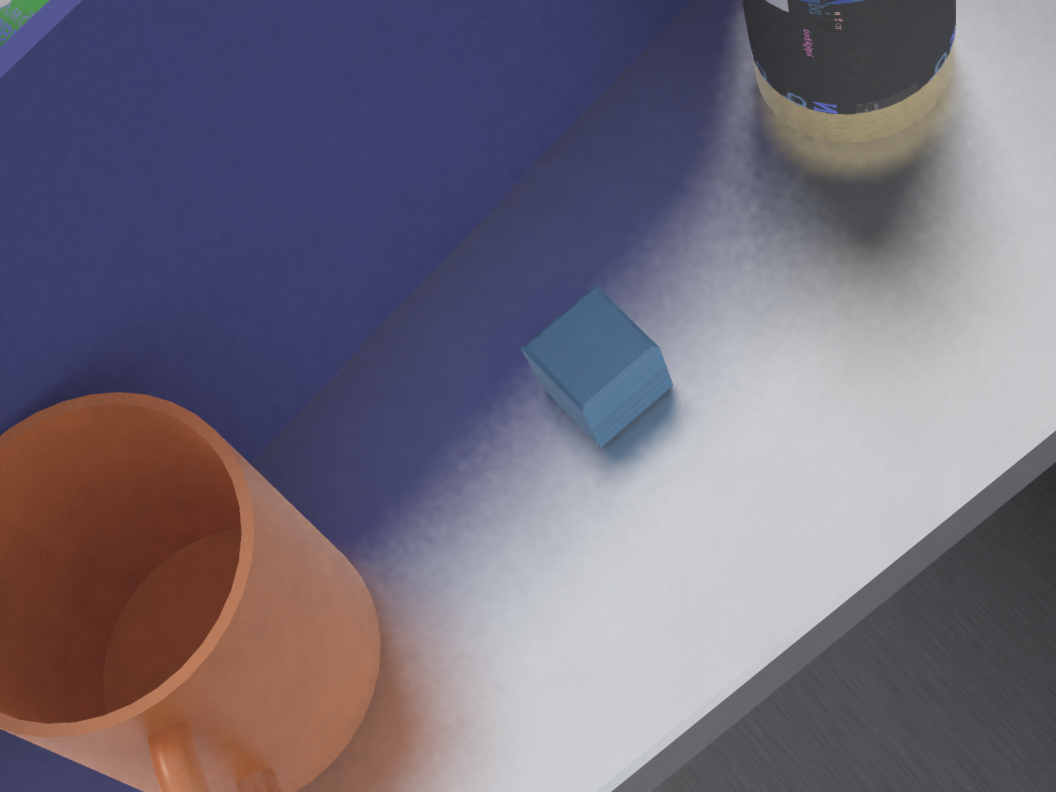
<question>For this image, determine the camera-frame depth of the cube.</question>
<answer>441 millimetres</answer>
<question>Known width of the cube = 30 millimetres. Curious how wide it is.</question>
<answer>30 millimetres</answer>
